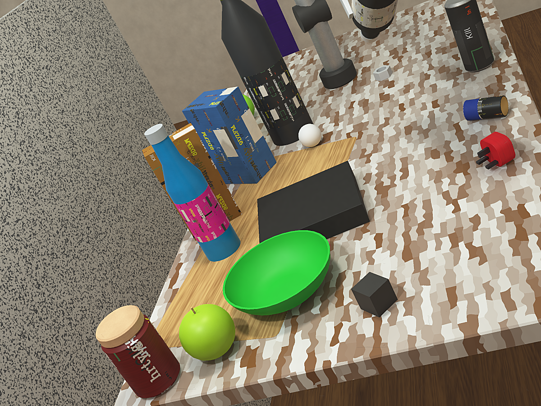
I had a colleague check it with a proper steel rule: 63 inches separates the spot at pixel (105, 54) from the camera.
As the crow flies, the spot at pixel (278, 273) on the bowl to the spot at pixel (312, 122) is 17 inches.
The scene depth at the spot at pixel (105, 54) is 63 inches.
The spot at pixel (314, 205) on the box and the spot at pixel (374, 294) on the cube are 9 inches apart.
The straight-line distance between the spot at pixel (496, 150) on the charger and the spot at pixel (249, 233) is 15 inches.
